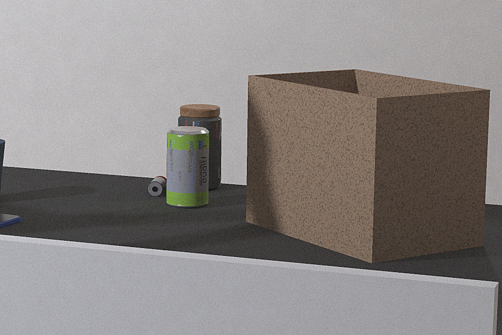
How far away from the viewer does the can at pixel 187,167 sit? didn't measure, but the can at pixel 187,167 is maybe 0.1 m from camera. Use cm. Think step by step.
True size ≈ 12.8 cm
Edges: (187, 208), (188, 126)
Apparent size = √((188 - 187)² + (208 - 126)²) = 82 px
Focal length ≈ 1400 px
Depth = focal length × true size / apparent size = 1400 × 12.8 / 82 = 218.5 cm
